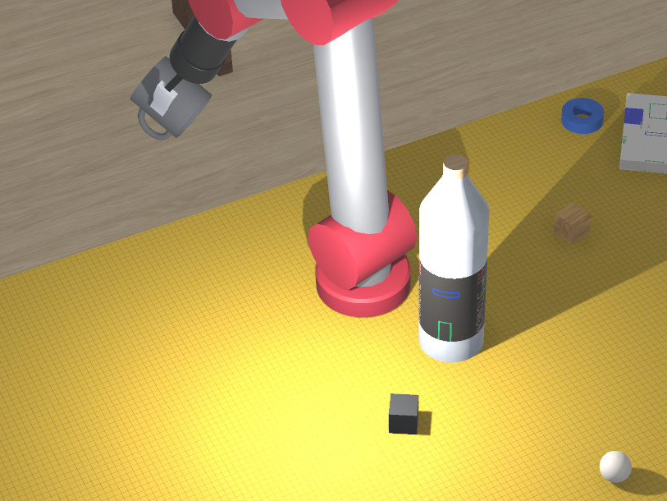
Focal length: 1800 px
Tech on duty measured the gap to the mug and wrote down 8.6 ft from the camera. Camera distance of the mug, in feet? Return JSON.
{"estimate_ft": 8.6}
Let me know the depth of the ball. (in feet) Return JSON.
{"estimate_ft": 7.3}
